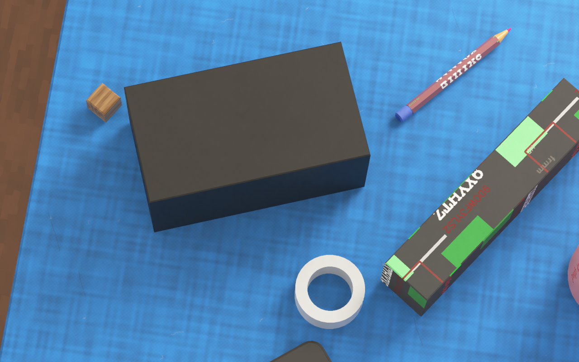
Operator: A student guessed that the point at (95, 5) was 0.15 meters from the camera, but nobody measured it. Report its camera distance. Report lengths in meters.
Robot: 1.42 meters, roughly.
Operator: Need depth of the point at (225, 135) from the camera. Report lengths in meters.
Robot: That's 1.31 meters.
